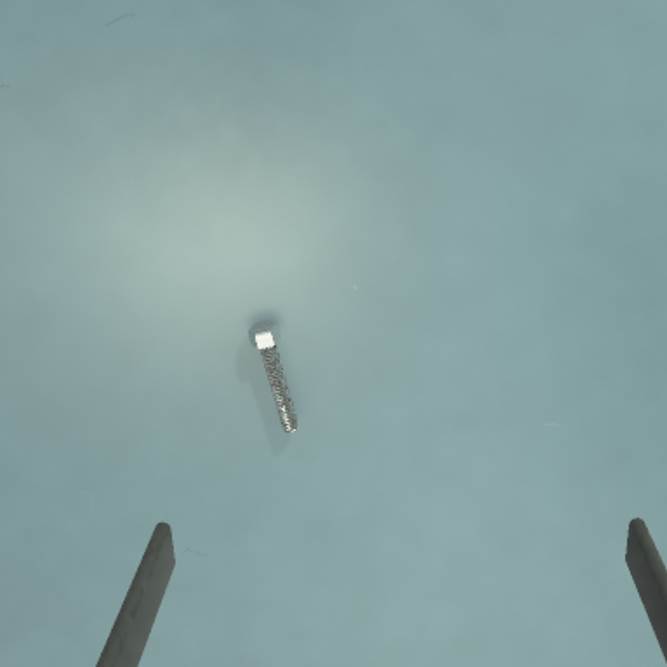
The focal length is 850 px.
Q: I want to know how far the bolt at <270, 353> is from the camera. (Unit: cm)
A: Around 29 centimeters
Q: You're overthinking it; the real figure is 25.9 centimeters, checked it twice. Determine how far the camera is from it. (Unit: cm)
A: 25.9 centimeters
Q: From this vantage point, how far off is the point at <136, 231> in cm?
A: Around 24.6 centimeters
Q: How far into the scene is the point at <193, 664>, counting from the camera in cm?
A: Around 32.1 centimeters
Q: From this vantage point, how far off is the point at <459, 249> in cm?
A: Around 25.6 centimeters
